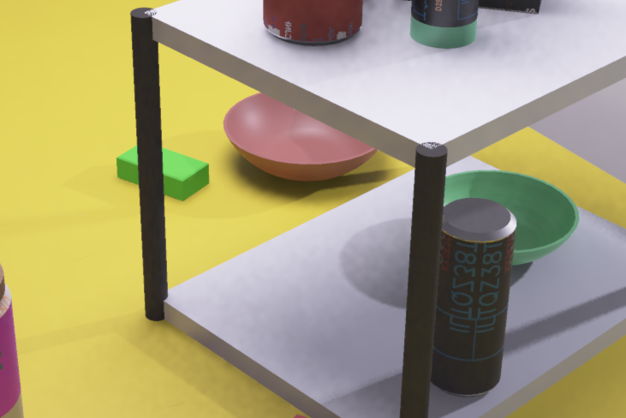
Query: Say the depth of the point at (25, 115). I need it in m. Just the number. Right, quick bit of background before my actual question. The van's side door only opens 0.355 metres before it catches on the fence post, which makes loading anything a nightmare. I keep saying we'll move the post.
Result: 1.39
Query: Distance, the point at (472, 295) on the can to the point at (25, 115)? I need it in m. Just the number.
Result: 0.598
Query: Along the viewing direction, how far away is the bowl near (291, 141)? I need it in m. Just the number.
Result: 1.344
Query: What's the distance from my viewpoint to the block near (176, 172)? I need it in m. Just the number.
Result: 1.254
